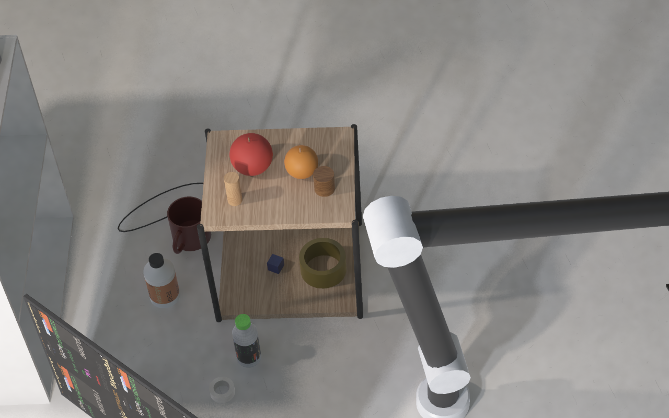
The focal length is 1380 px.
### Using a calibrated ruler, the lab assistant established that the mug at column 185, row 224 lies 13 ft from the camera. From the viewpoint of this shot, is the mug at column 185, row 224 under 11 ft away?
no

